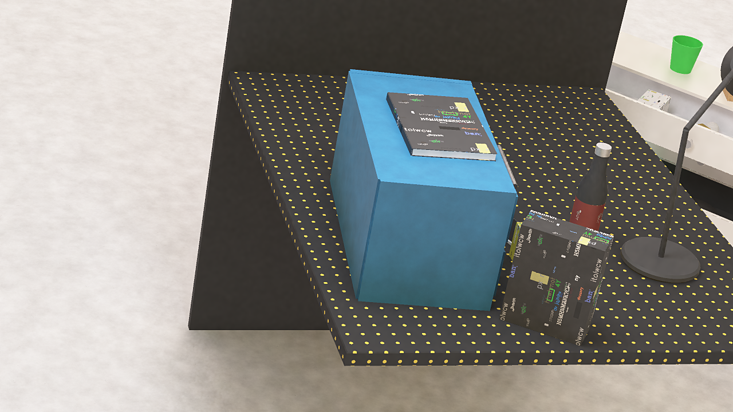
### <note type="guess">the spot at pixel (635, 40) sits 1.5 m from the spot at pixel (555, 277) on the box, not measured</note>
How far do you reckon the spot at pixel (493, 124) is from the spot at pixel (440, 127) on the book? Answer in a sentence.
My estimate is 0.71 m.

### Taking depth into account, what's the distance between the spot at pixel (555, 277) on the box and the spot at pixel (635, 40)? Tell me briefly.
Around 2.06 m.

